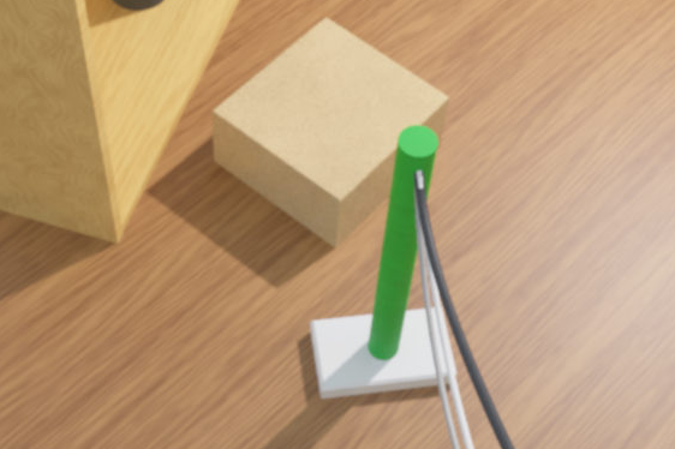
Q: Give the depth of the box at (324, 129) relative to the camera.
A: 86.5 centimeters
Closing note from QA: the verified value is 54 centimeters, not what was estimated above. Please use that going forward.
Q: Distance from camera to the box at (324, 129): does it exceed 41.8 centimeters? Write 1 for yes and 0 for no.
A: 1
